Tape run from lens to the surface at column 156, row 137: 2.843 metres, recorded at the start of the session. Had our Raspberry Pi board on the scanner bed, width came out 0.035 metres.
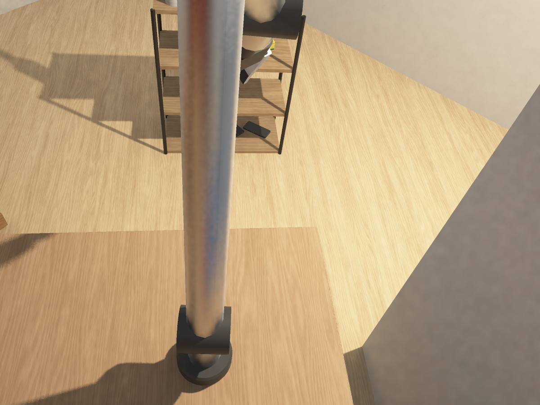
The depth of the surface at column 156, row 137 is 2.843 metres.
